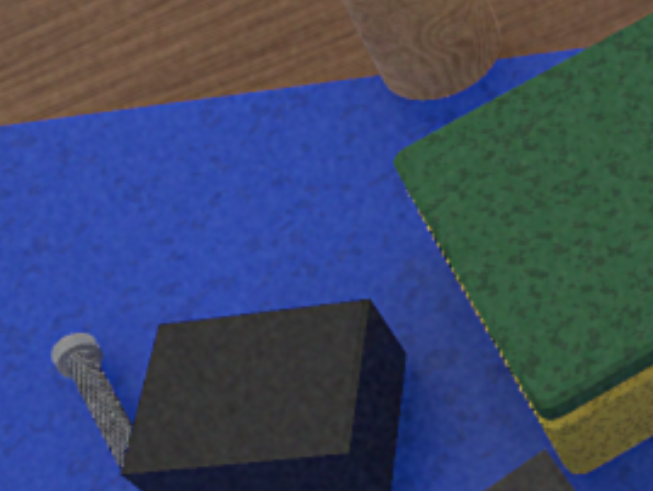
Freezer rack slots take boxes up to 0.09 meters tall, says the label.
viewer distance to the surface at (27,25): 0.352 meters
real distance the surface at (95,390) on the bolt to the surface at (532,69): 0.117 meters
